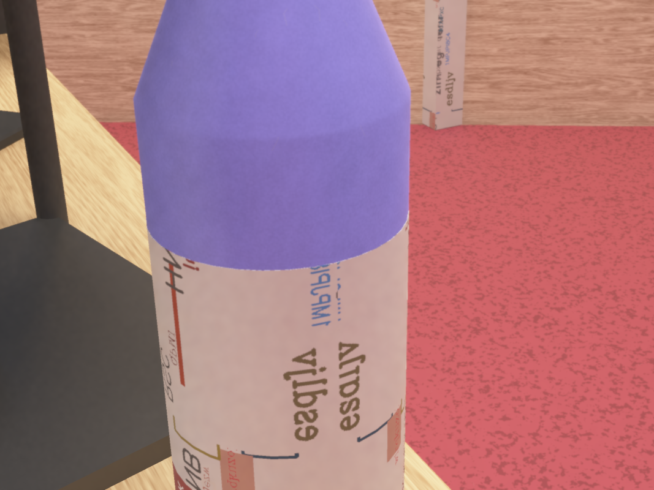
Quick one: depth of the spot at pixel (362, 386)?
About 28.5cm.

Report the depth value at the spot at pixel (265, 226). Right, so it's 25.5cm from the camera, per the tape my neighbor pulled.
The answer is 25.5cm.

